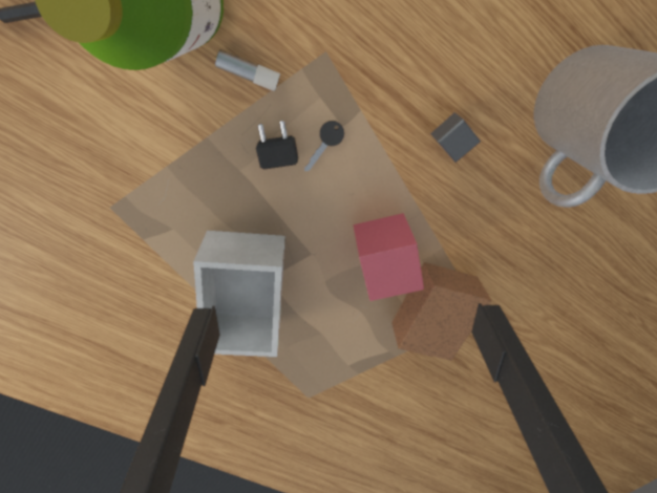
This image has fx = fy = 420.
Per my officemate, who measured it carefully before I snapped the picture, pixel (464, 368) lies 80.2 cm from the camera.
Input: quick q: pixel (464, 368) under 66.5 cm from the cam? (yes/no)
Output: no
